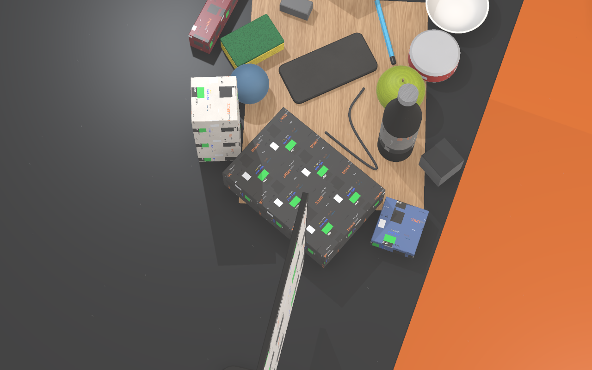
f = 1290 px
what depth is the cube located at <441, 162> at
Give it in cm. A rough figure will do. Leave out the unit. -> 208
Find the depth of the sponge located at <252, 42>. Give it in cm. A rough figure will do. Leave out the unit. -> 215
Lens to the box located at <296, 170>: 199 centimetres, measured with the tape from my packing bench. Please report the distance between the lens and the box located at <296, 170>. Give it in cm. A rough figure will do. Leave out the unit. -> 199
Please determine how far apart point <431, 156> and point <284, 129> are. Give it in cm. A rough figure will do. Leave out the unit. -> 23
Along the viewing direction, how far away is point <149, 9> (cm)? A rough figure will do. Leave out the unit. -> 214
